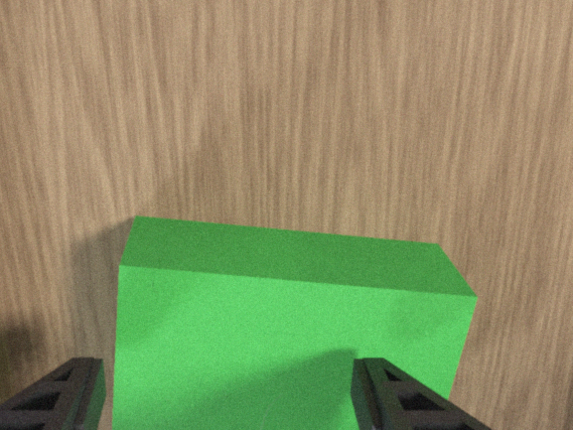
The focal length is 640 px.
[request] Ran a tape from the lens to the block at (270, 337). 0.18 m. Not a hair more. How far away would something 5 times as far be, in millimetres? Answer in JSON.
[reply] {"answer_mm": 900}
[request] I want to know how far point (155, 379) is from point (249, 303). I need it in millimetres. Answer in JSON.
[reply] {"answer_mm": 37}
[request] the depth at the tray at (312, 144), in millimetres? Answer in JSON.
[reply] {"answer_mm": 197}
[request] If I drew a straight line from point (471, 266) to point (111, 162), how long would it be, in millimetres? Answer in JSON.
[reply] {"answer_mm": 122}
